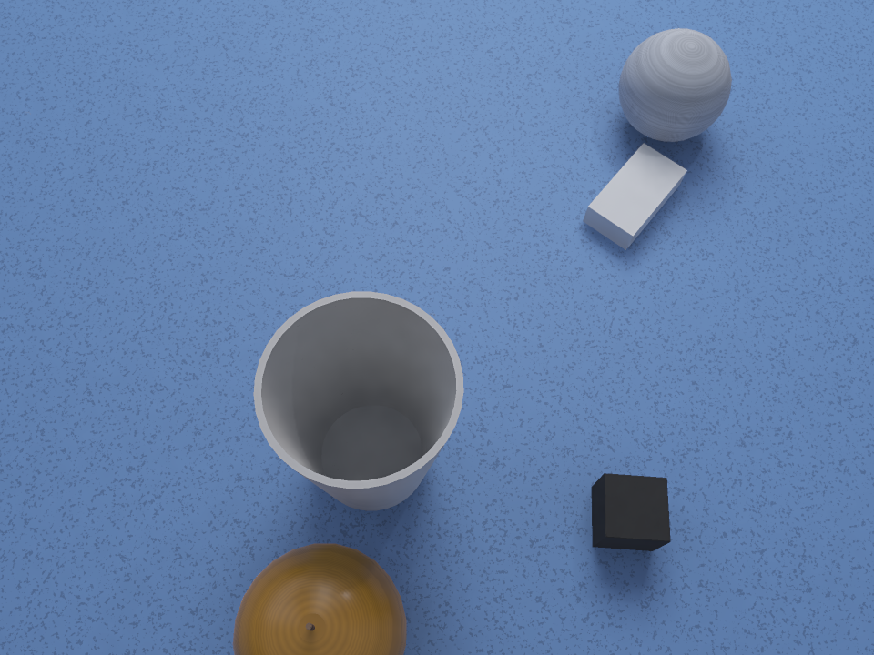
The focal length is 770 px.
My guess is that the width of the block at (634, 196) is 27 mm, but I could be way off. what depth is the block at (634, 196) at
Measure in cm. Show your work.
True size ≈ 3.4 cm
Edges: (613, 177), (655, 213)
Size in pixels = sqrt((655 - 613)^2 + (213 - 177)^2) = 55 px
Depth = focal length * true size / size in pixels = 770 * 3.4 / 55 = 47.6 cm
